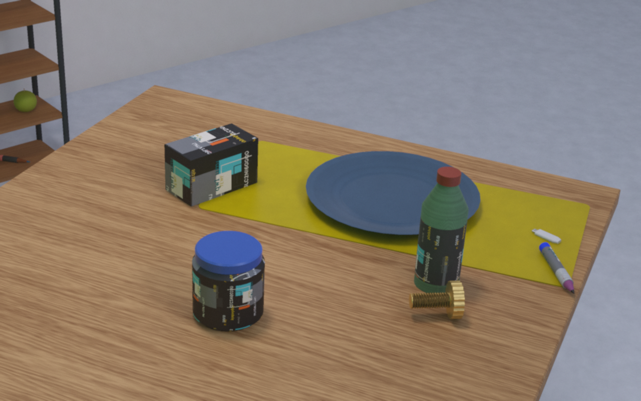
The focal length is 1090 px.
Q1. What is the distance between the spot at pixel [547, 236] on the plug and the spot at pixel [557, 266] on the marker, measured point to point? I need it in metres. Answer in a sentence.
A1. The spot at pixel [547, 236] on the plug and the spot at pixel [557, 266] on the marker are 0.09 meters apart.

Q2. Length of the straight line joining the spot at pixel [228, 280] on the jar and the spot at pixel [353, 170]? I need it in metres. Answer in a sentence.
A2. In the real scene, the spot at pixel [228, 280] on the jar and the spot at pixel [353, 170] are separated by 0.46 meters, point to point.

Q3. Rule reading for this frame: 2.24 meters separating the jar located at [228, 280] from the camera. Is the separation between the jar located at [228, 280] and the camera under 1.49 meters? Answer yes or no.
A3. No.

